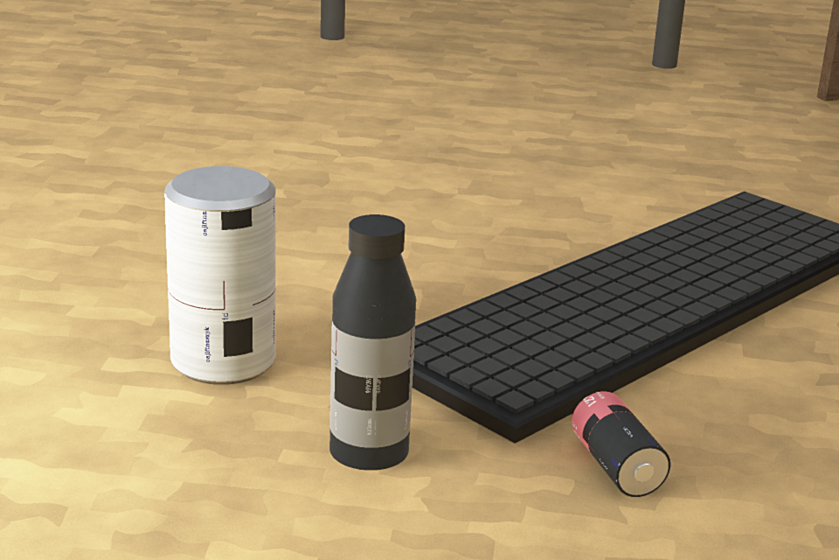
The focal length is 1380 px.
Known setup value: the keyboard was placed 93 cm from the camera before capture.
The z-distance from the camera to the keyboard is 93 cm.
